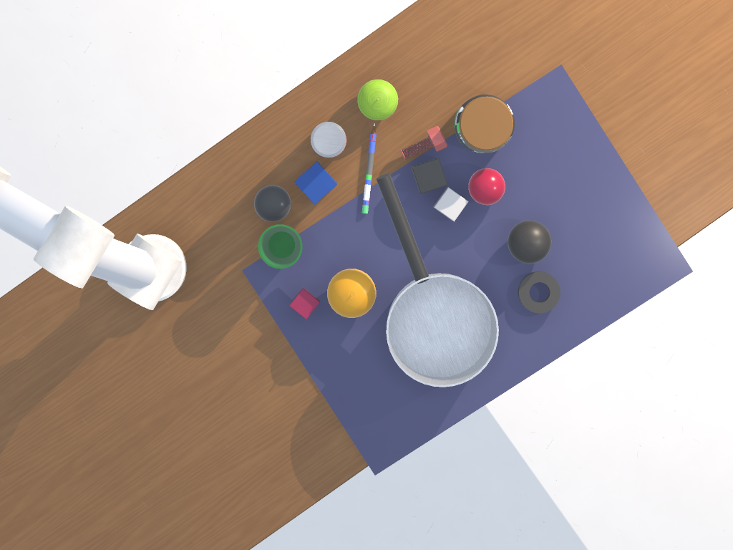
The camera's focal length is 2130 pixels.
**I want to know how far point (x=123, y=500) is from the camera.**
10.9 ft

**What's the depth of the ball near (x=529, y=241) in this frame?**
10.6 ft

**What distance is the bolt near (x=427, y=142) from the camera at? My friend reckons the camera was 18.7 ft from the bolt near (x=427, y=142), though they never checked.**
10.7 ft

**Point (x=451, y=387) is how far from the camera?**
10.9 ft

